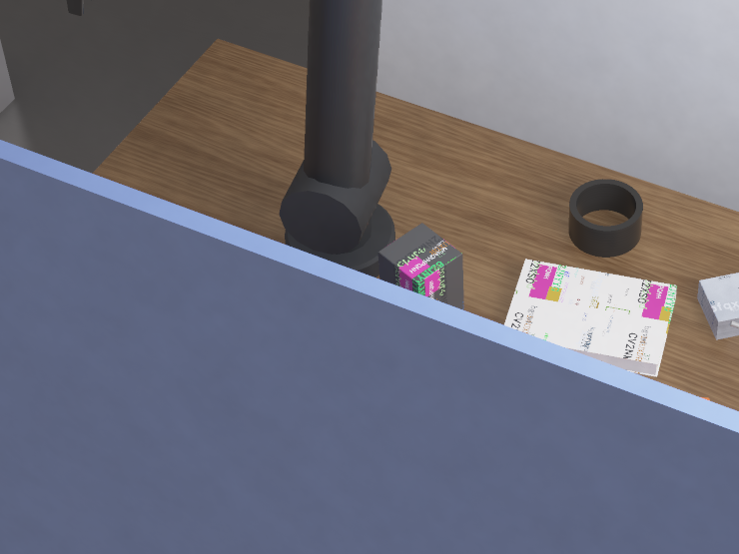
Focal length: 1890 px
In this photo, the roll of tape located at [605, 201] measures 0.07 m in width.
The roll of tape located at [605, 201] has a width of 0.07 m.
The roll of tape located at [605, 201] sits 1.89 m from the camera.
